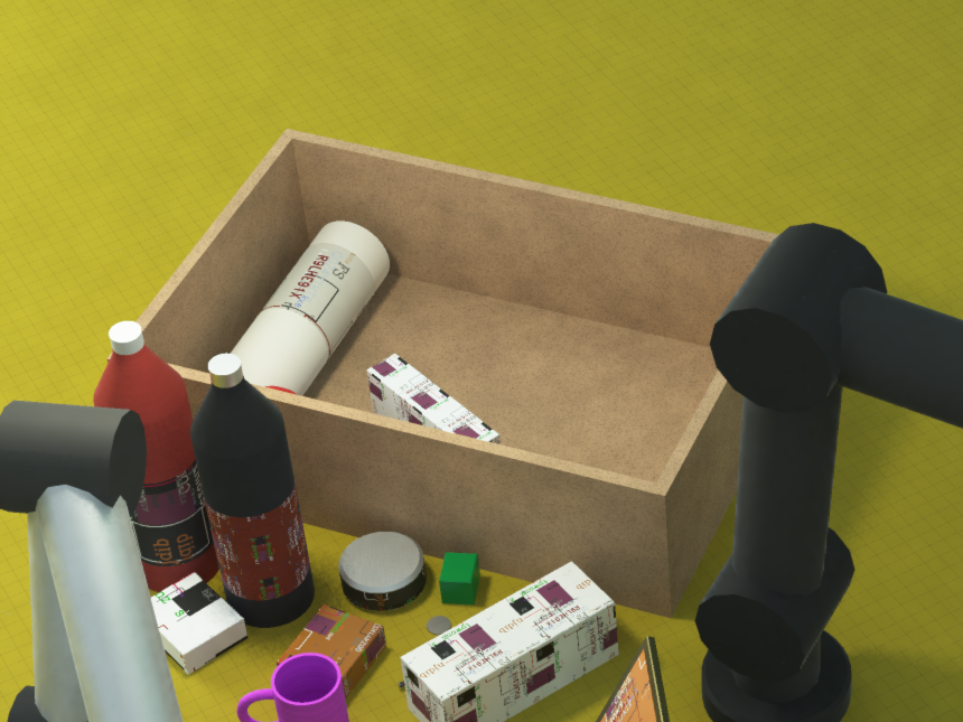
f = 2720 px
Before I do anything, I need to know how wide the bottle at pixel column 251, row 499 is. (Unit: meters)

0.09

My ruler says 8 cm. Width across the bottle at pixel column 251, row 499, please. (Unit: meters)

0.08

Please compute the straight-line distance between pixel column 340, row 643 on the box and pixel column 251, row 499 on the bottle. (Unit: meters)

0.16

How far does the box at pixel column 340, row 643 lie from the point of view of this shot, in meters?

2.47

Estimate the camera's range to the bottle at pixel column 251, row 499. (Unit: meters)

2.41

